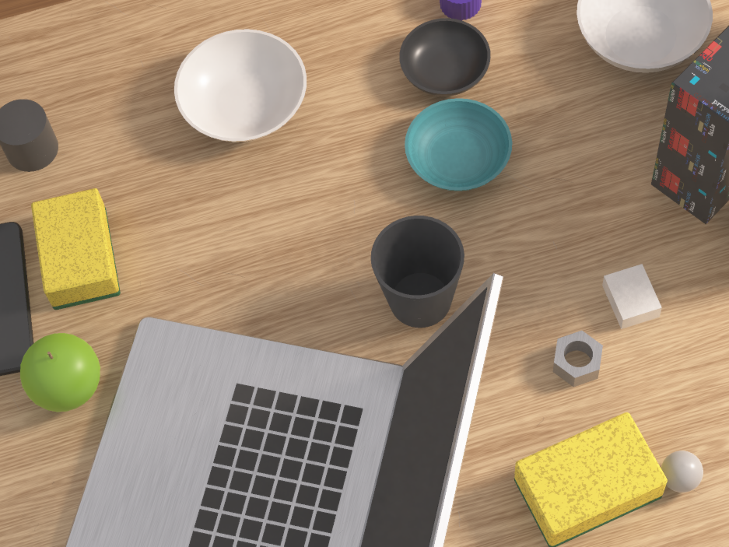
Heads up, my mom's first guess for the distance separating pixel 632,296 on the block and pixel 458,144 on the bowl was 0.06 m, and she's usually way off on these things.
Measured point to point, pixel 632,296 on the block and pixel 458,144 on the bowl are 0.22 m apart.
